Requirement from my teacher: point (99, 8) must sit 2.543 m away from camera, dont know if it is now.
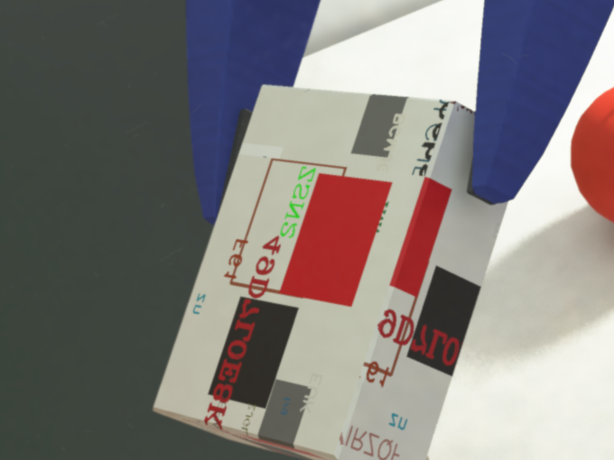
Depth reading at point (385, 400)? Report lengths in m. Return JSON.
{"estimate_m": 0.495}
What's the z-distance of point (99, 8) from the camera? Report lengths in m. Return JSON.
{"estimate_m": 3.4}
